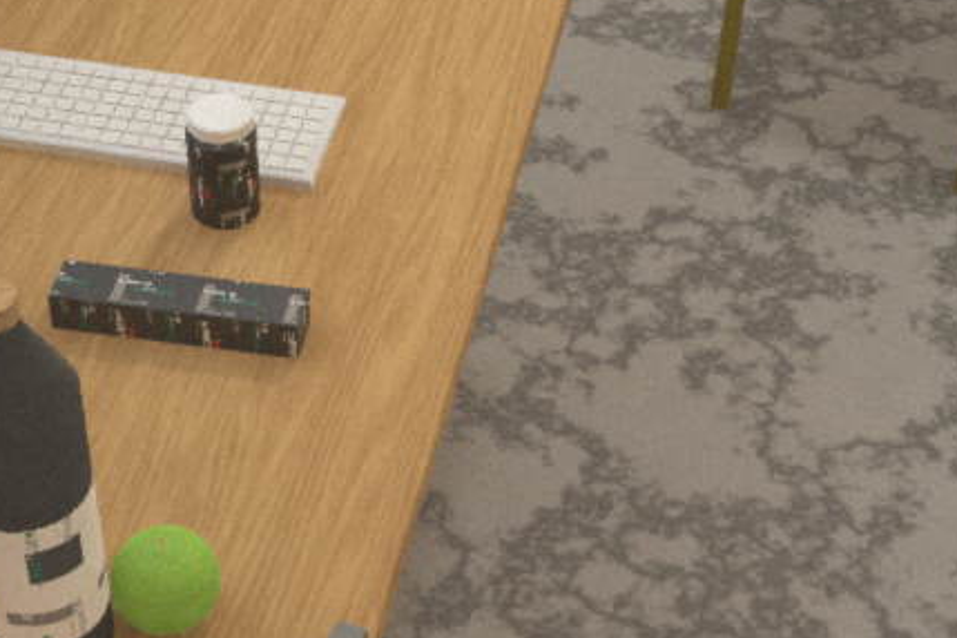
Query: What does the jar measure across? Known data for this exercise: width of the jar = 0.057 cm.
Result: I think there's been a mix-up: it looks like 0.057 meters, not 0.057 cm.
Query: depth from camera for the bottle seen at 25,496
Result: Close to 1.168 meters.
